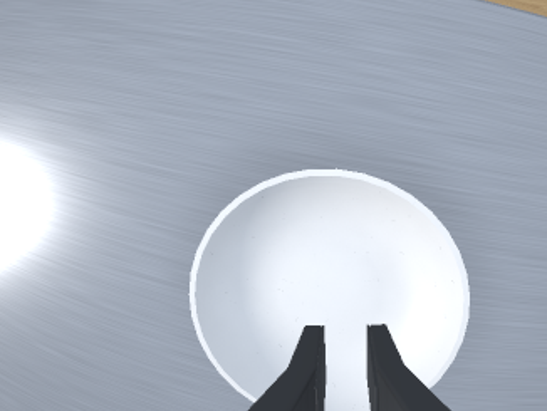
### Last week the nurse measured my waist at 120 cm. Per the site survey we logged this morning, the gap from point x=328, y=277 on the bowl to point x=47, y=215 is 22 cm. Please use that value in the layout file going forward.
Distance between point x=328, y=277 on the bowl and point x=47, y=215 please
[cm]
22 cm.

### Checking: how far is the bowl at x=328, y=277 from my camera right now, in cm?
27.9 cm.

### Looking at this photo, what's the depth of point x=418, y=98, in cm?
25.5 cm.

